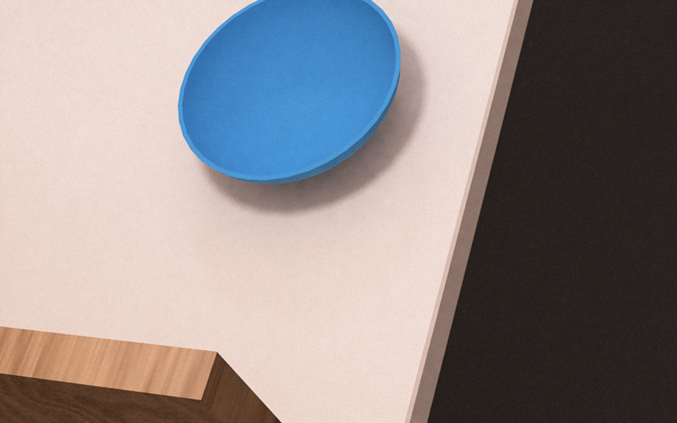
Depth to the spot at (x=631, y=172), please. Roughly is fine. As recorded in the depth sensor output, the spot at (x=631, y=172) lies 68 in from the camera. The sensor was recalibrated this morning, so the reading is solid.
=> 68 in
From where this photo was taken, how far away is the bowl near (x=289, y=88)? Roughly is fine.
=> approx. 41 in
